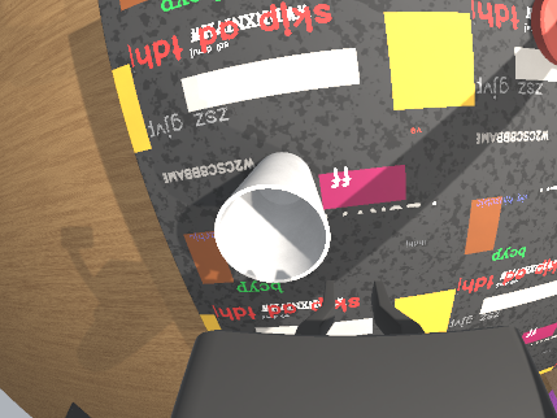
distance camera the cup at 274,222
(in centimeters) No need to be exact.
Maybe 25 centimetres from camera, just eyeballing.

31 centimetres from the camera.

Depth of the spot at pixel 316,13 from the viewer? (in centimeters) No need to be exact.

Approximately 25 centimetres.

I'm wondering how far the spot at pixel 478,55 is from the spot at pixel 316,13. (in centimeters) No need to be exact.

My estimate is 16 centimetres.

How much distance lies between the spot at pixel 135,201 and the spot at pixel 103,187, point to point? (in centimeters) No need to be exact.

About 14 centimetres.

